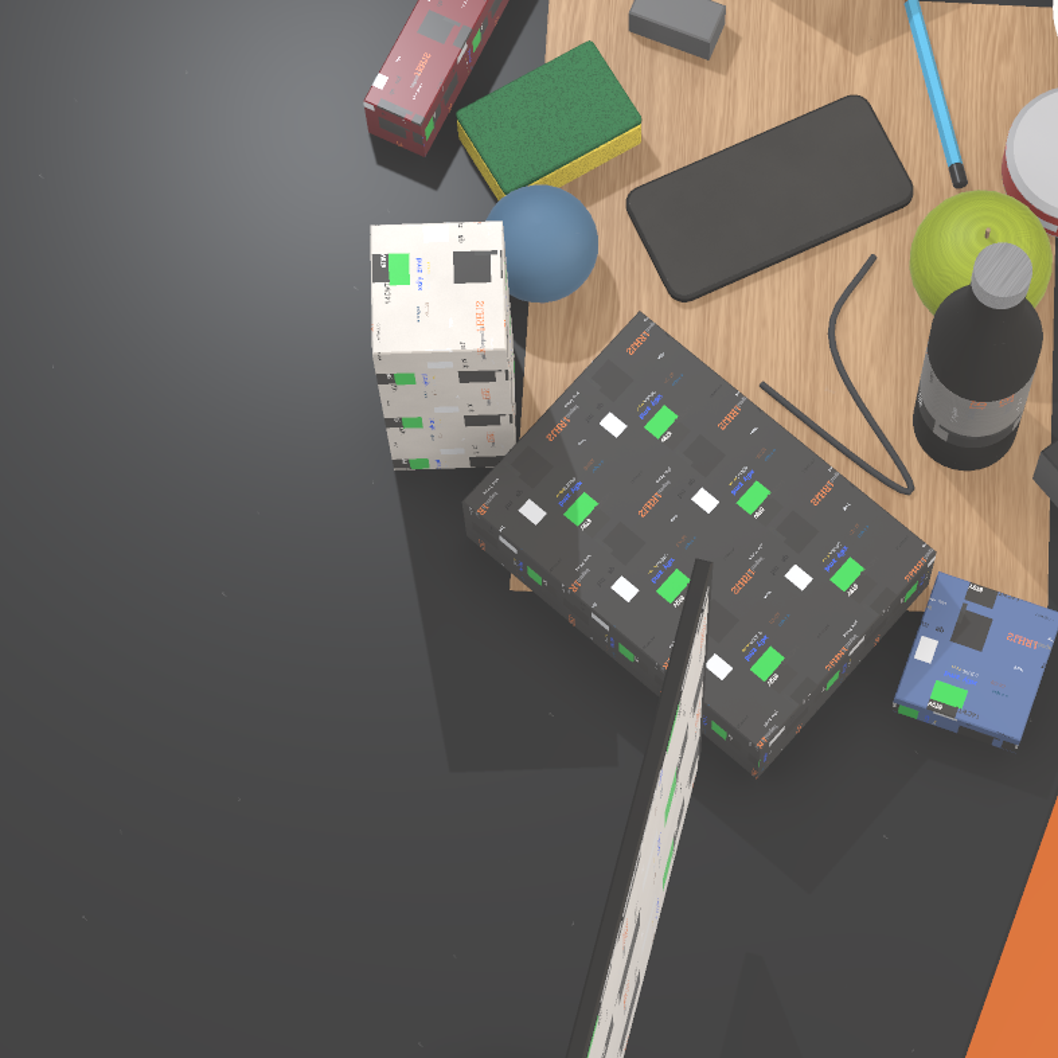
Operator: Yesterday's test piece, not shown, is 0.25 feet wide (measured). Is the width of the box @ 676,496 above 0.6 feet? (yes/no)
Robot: No.
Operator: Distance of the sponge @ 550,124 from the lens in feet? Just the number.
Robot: 7.1
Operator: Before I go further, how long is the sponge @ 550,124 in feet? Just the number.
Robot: 0.3
